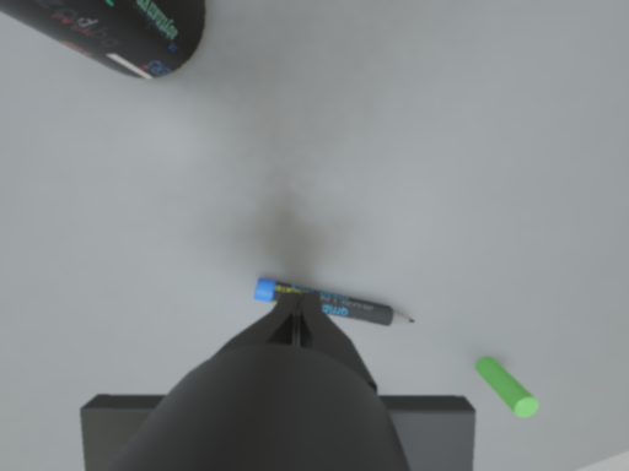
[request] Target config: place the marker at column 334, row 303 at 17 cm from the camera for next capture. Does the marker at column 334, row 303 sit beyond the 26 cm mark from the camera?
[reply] No.
